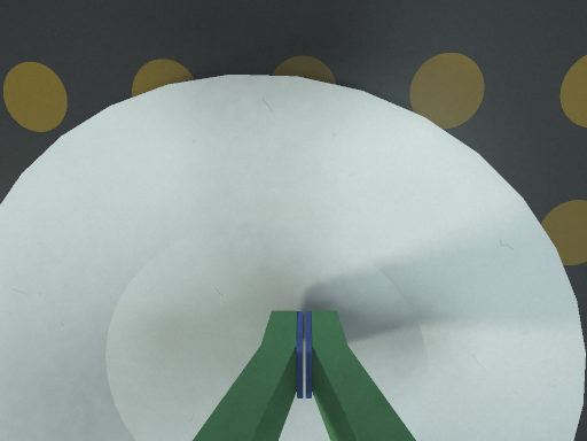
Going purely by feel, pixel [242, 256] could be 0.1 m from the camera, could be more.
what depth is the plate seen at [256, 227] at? 0.132 m or so.
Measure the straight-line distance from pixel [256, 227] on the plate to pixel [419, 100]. approx 0.072 m
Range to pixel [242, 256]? That's 0.135 m.
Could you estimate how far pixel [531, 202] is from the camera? About 0.127 m.
